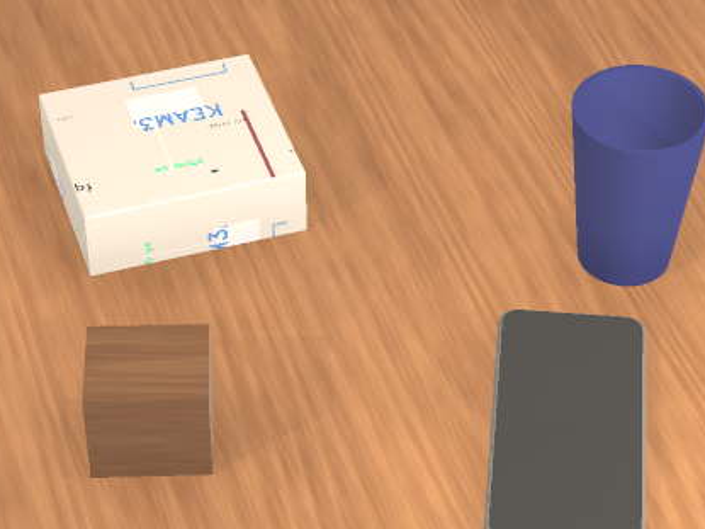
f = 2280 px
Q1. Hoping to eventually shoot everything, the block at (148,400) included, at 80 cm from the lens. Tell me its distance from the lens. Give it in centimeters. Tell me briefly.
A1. Estimated at 103 cm.

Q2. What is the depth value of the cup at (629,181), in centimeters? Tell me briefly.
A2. Approximately 110 cm.

